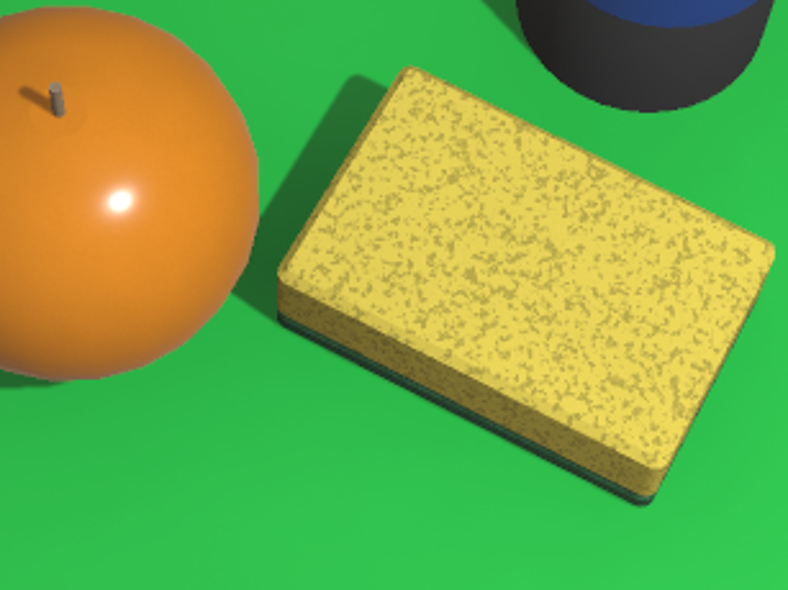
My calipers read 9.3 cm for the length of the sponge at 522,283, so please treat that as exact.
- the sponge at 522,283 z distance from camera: 57.1 cm
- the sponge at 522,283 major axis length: 9.3 cm
